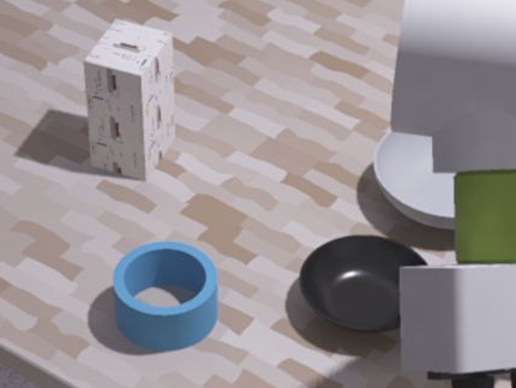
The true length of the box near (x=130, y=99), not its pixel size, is 15 centimetres.
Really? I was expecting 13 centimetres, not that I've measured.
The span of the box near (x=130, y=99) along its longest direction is 15 centimetres.
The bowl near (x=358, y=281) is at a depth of 156 centimetres.
